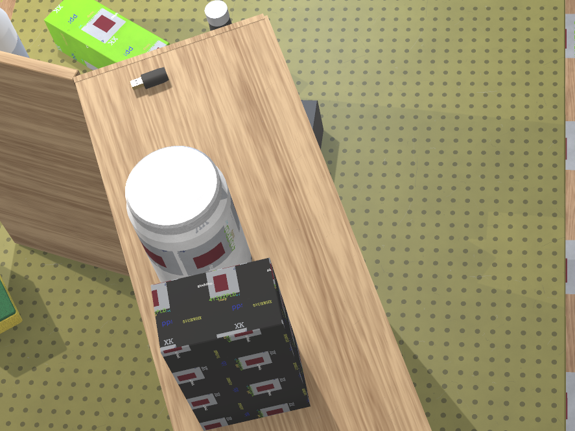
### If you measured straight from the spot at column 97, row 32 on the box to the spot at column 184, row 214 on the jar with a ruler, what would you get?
approx. 0.907 m

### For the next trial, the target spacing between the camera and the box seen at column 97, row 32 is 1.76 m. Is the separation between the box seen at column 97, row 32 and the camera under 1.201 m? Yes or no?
no

